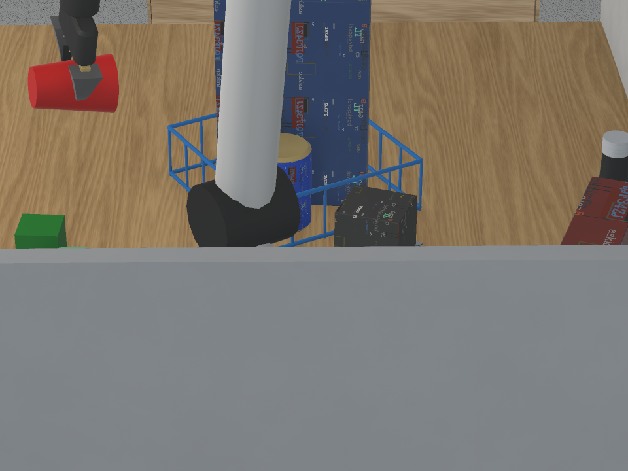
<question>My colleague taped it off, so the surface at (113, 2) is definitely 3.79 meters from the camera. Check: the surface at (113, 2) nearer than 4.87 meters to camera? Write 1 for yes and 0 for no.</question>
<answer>1</answer>
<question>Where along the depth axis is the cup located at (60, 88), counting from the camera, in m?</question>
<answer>~1.9 meters.</answer>
